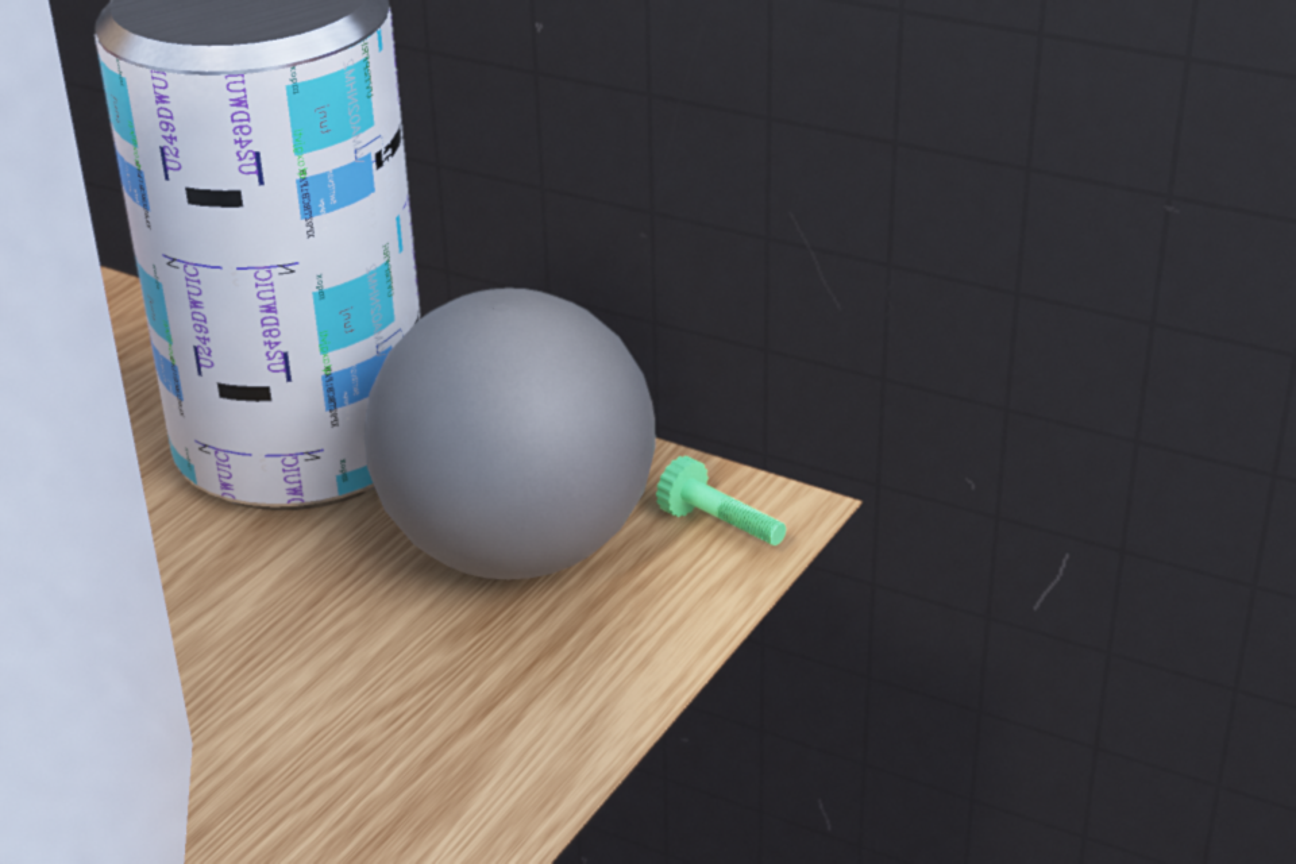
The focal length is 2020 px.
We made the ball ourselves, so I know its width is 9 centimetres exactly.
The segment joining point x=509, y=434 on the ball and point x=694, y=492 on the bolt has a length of 10 centimetres.
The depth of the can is 63 centimetres.
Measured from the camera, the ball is 60 centimetres away.
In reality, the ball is 9 centimetres wide.
